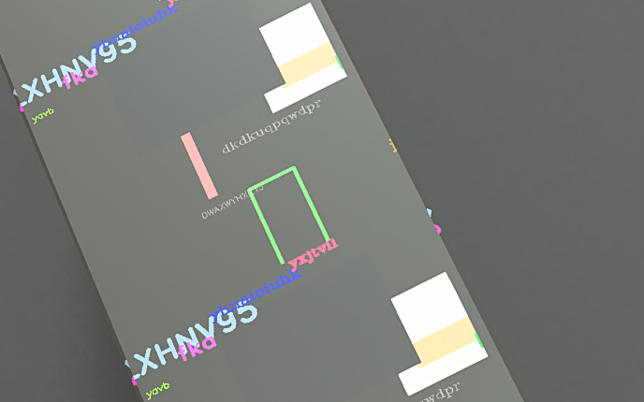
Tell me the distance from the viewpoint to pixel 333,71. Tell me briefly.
Pixel 333,71 has a depth from the camera of 561 mm.
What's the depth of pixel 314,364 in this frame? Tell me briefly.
The distance between the lens and pixel 314,364 is 530 mm.
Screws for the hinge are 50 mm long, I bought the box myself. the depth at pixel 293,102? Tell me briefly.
The scene depth at pixel 293,102 is 560 mm.
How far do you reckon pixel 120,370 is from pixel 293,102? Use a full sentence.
Measured in 3D, the distance from pixel 120,370 to pixel 293,102 is 225 mm.
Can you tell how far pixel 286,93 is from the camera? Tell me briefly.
Along the camera's viewing axis, pixel 286,93 is 562 mm out.
